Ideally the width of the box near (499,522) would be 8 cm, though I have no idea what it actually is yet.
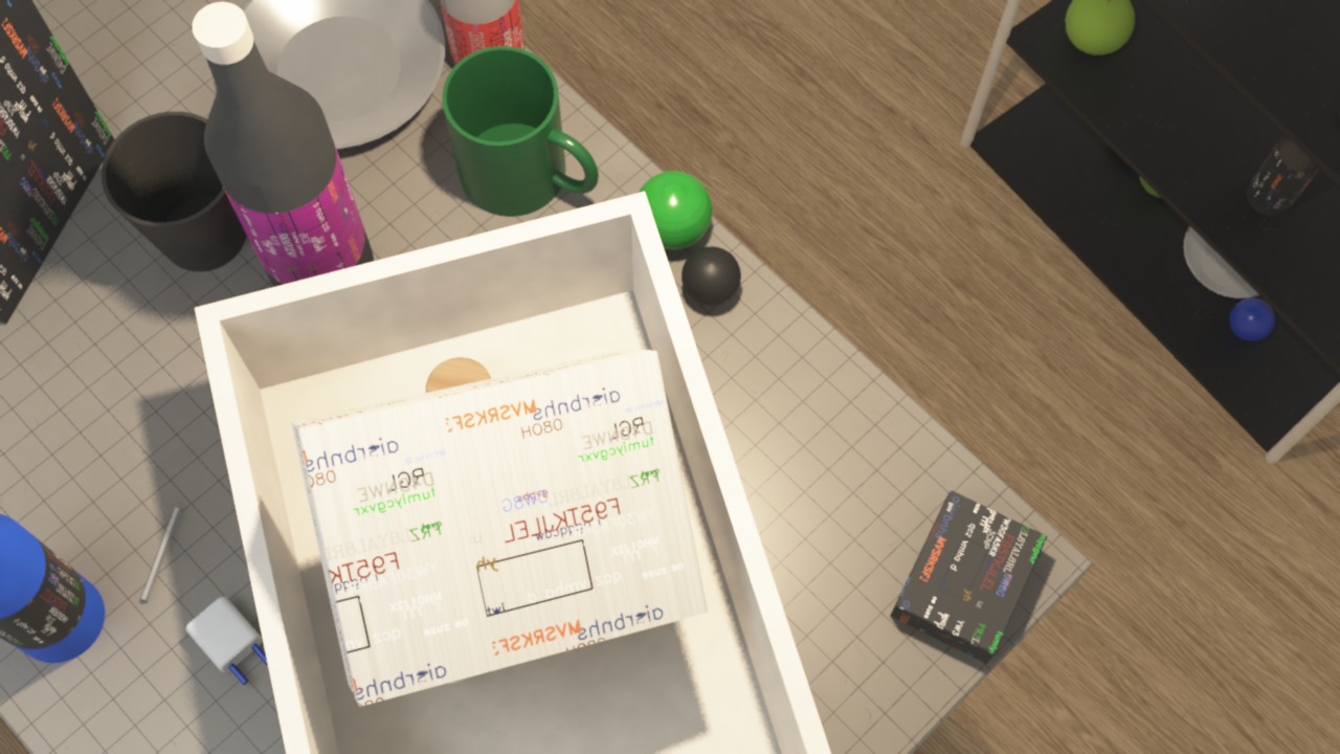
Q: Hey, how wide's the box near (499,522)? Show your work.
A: Depth ~ 93.7 cm
Edges: (323, 565), (683, 486)
Apparent span = sqrt((683 - 323)**2 + (565 - 486)**2) = 369 px
Focal length ~ 1620 px
Real span = depth * apparent span / focal length = 93.7 * 369 / 1620 = 21.3 cm
